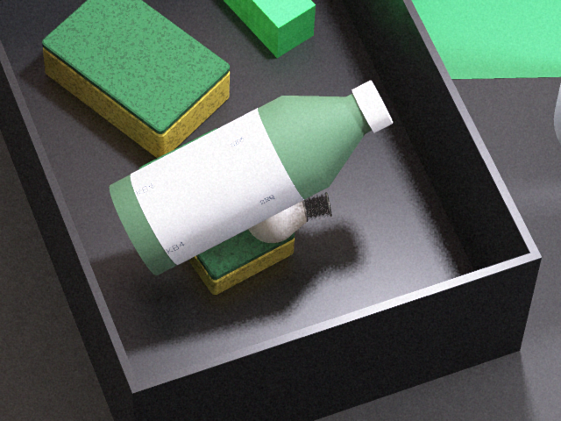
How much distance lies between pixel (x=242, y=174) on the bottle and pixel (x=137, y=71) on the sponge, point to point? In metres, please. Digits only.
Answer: 0.16
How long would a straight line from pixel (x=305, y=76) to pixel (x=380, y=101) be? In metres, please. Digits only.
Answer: 0.18
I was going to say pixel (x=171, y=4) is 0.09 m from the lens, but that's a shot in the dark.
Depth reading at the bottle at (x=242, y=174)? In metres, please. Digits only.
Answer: 1.51
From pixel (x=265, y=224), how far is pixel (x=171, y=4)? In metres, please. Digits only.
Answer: 0.22
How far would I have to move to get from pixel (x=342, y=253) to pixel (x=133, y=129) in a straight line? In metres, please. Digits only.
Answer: 0.16
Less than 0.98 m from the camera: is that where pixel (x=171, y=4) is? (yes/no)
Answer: no
